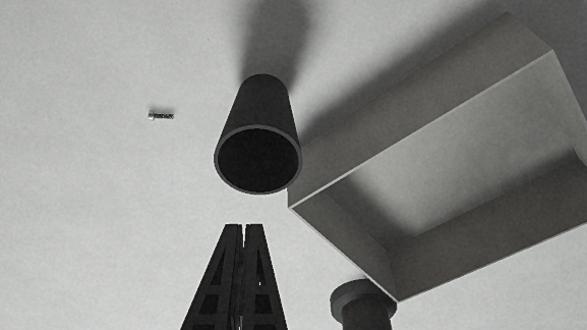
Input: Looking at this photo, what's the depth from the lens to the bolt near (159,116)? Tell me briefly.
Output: Around 15.5 in.
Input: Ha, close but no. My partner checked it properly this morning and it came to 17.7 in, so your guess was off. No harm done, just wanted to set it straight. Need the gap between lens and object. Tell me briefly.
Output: 17.7 in from the camera.
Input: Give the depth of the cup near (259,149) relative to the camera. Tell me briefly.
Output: It's 16.6 in away.
